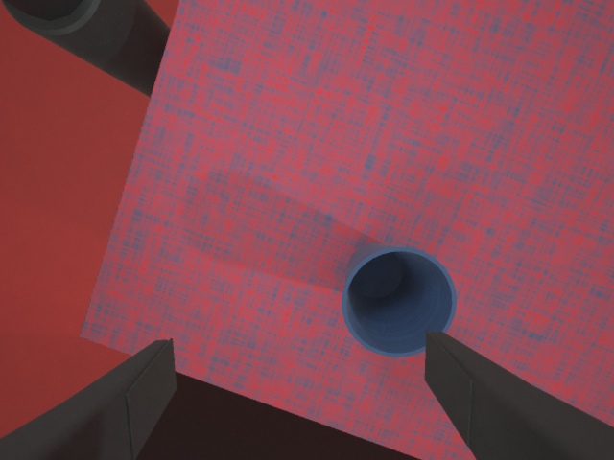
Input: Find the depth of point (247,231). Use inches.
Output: 12 inches
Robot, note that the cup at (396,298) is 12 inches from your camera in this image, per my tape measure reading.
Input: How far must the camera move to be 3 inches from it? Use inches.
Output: 9 inches
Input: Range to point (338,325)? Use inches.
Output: 12.9 inches
